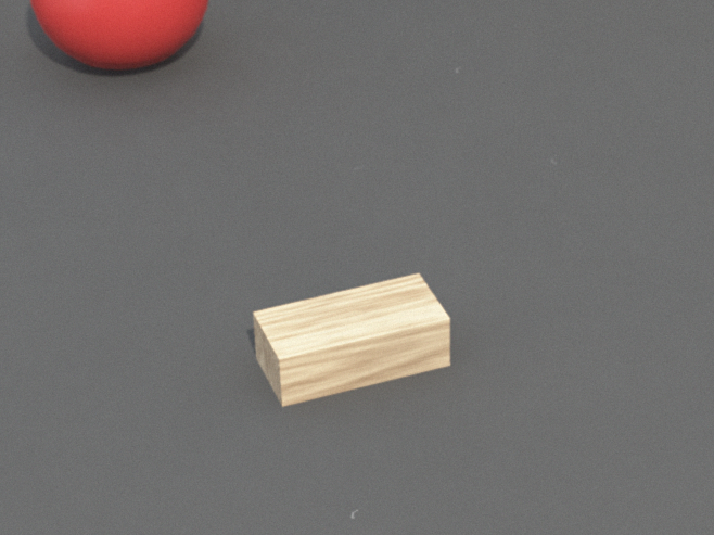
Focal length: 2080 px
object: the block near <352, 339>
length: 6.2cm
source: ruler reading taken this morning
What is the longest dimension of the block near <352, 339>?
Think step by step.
Physical size = 6.2 cm (your figure)
No estimate is needed, so the answer is 6.2 cm.
